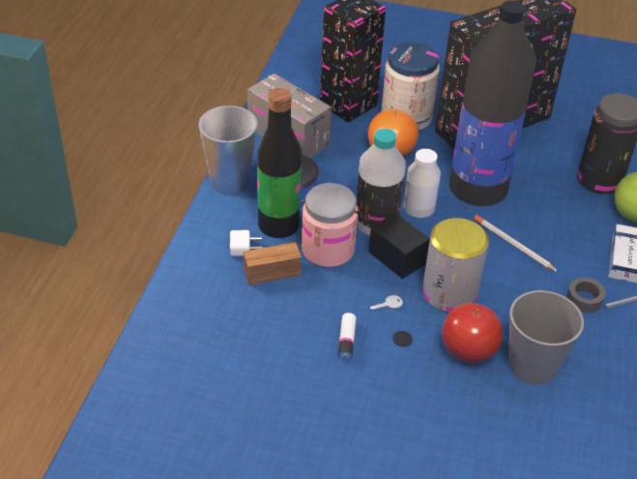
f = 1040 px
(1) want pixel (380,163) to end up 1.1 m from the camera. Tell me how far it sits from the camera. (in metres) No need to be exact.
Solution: 1.4
